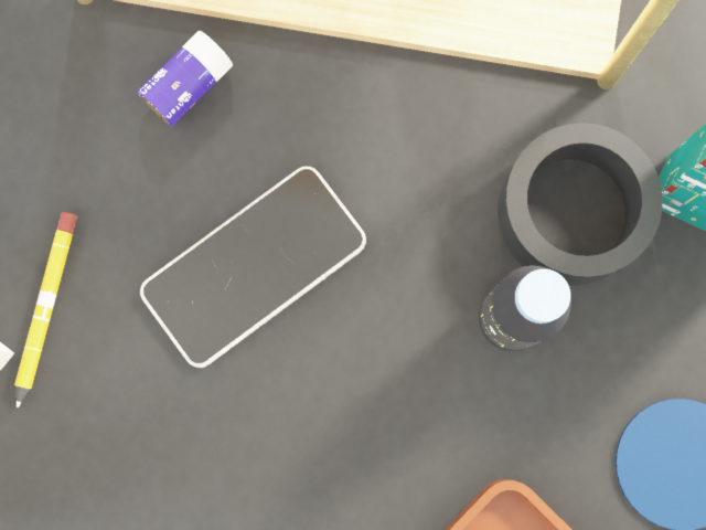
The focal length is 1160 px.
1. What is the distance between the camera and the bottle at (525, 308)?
662 millimetres.
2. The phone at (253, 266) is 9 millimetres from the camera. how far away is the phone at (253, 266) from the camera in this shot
9 millimetres can't be right. It looks like about 797 millimetres.
